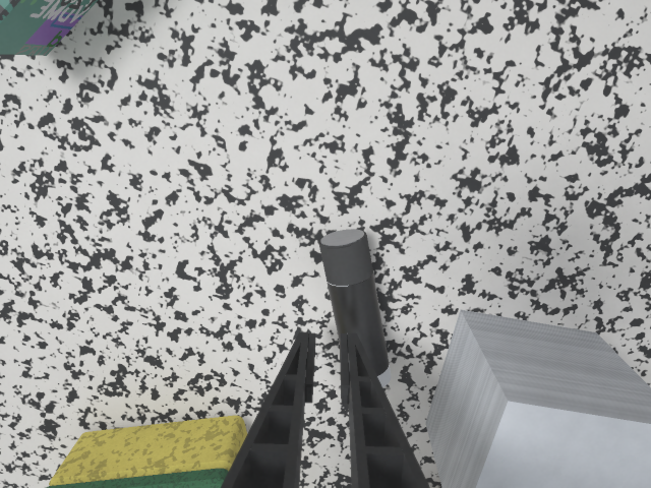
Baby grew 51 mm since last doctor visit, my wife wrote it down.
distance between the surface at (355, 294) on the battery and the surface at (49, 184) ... 97 mm
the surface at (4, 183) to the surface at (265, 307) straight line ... 87 mm
